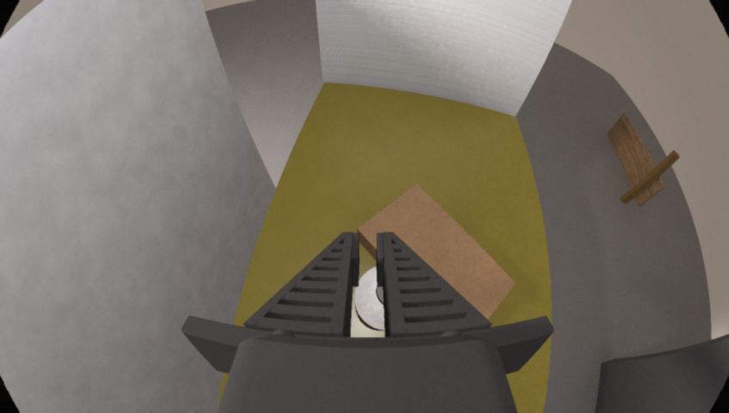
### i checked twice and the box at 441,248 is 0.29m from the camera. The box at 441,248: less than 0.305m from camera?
yes

